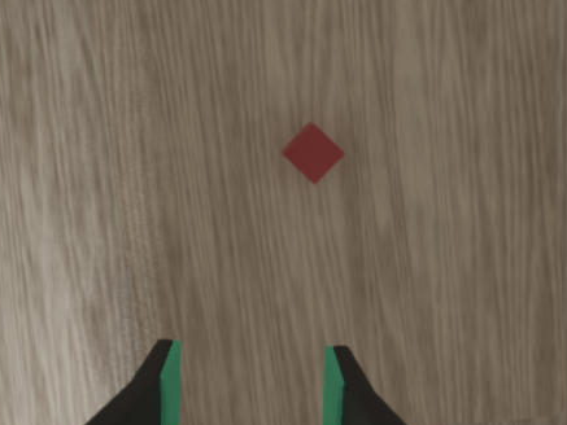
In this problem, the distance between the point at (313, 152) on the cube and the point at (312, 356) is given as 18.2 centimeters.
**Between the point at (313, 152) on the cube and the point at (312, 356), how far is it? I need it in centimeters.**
18.2 centimeters.

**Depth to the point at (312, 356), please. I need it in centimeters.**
46.9 centimeters.

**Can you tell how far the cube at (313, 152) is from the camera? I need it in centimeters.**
39.9 centimeters.

